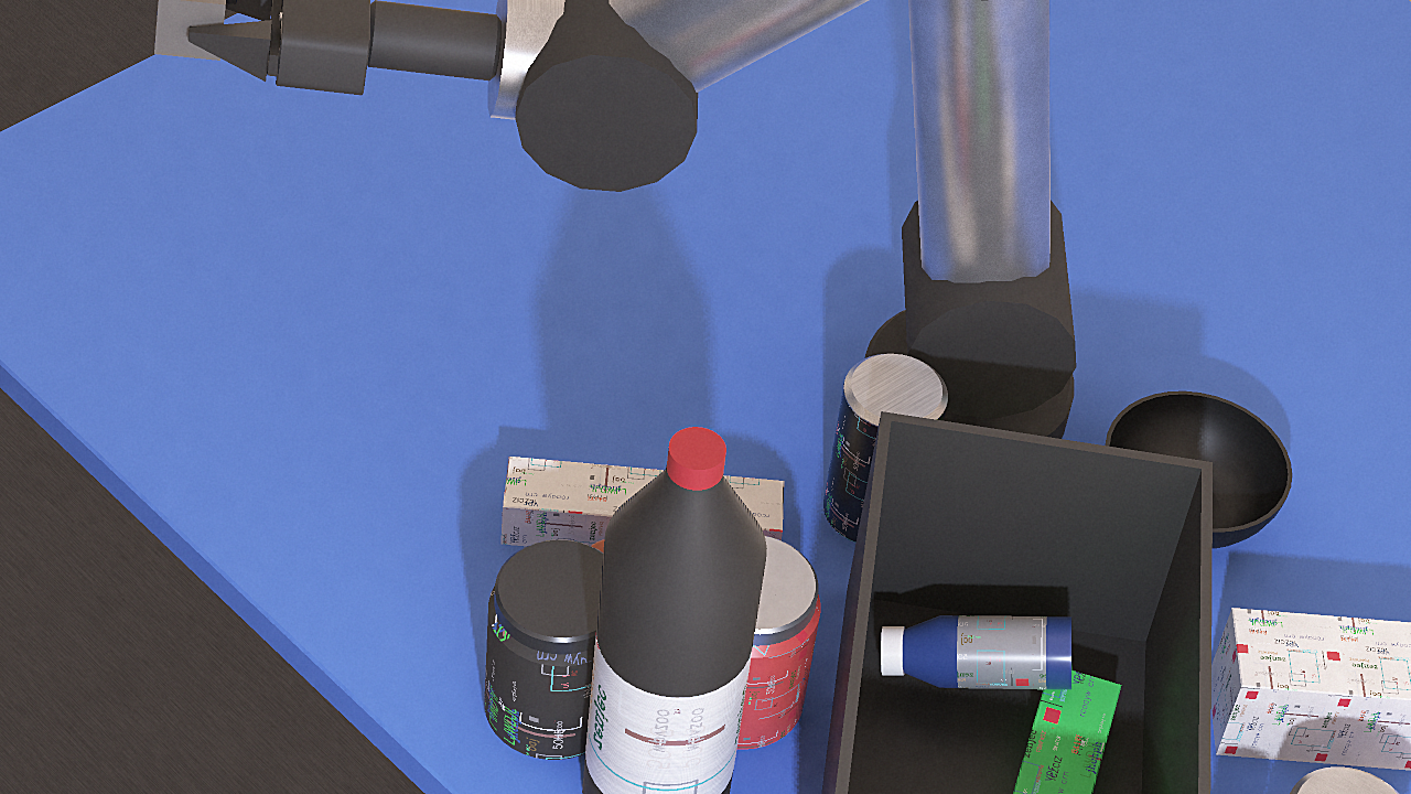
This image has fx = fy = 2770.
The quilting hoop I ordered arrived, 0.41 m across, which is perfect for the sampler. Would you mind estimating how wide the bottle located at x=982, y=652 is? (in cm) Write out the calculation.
Depth ≈ 167.2 cm
Edges: (976, 687), (977, 615)
Apparent size = √((977 - 976)² + (687 - 615)²) = 72 px
Actual size = depth × apparent size / focal length = 167.2 × 72 / 2770 = 4.3 cm
